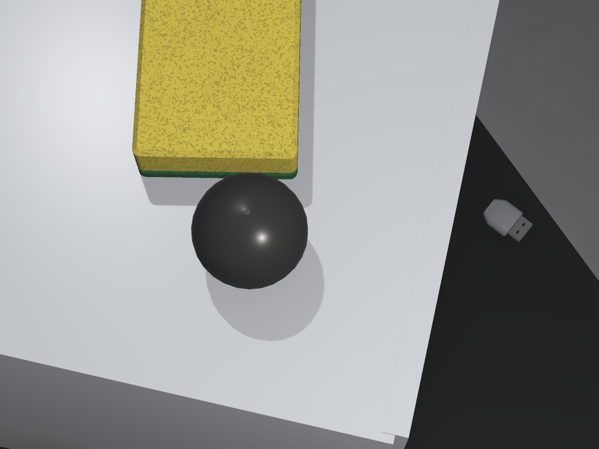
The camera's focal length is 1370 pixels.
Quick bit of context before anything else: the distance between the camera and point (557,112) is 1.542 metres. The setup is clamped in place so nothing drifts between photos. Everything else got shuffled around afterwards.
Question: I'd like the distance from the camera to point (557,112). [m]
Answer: 1.542 metres

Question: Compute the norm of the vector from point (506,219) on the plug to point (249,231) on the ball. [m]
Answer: 0.386 metres

